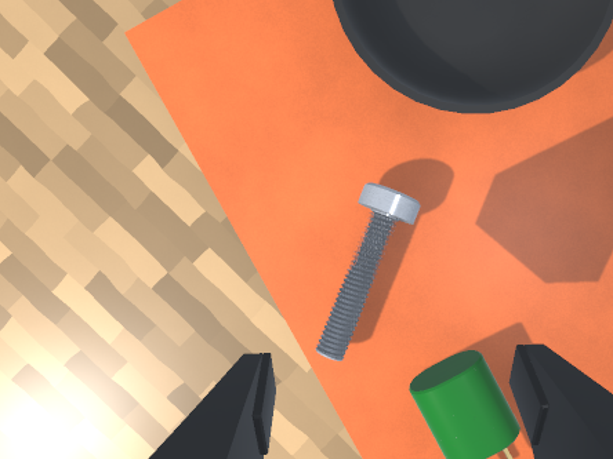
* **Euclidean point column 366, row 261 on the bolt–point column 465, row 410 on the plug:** 0.065m.
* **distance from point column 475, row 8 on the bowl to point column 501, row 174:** 0.065m.
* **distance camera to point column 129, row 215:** 0.225m.
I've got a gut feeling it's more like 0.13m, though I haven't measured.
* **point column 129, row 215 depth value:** 0.225m.
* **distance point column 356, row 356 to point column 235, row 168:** 0.091m.
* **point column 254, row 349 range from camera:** 0.22m.
